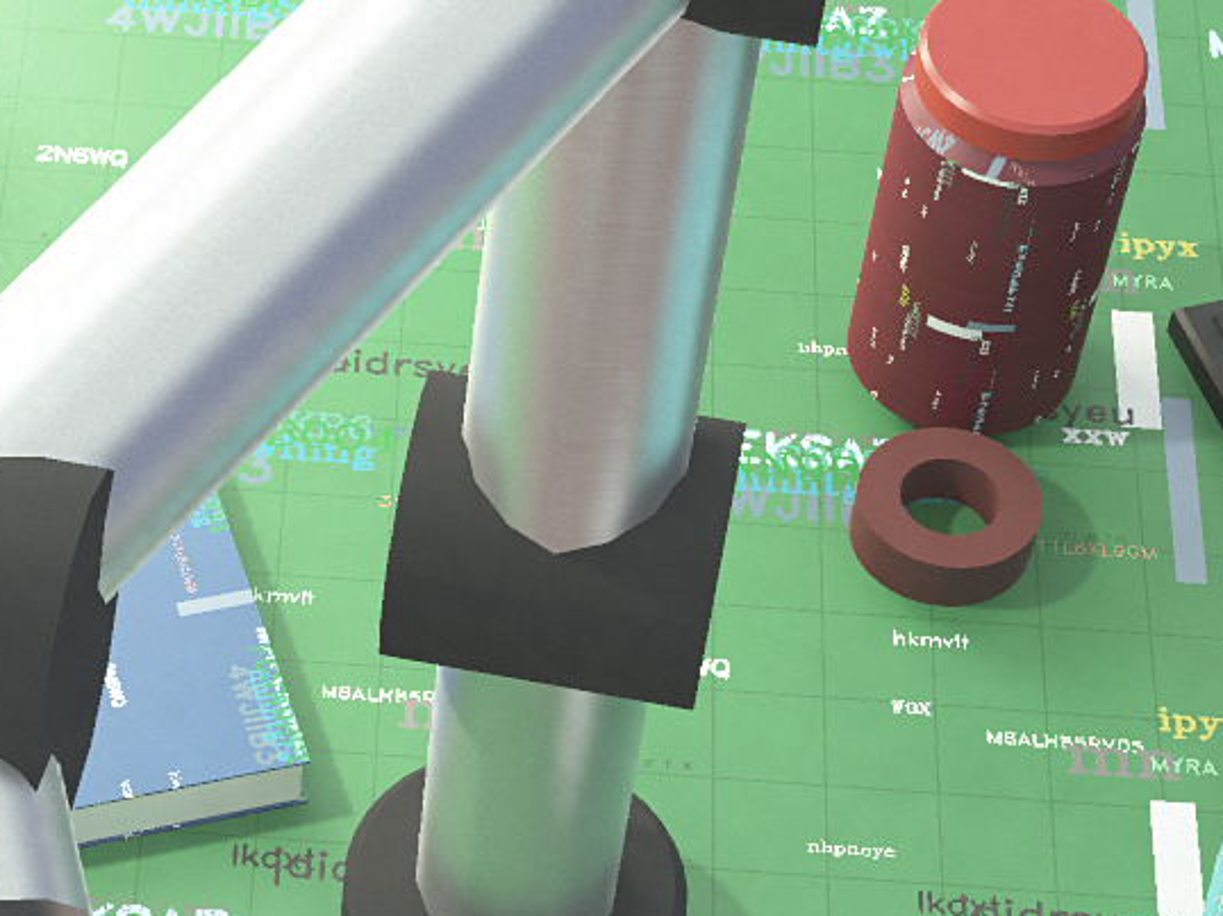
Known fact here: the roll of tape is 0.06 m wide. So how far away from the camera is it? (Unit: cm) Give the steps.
Real size = 6.0 cm, as given
Opposite edges: (855, 491), (1032, 541)
Size in pixels = sqrt((1032 - 855)**2 + (541 - 491)**2) = 184 px
Focal length ~ 4070 px
Distance from the camera = focal length * real size / size in pixels = 4070 * 6.0 / 184 = 132.7 cm
